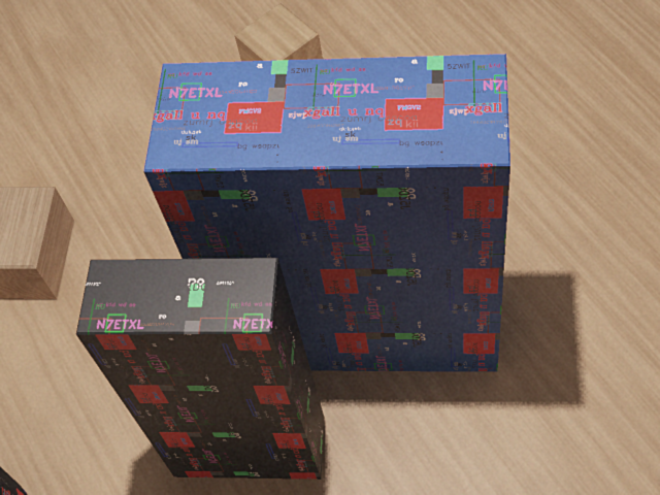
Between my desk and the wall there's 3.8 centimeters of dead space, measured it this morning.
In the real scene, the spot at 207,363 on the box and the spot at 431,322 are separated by 14.4 centimeters, point to point.
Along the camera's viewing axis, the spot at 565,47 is 72.9 centimeters out.
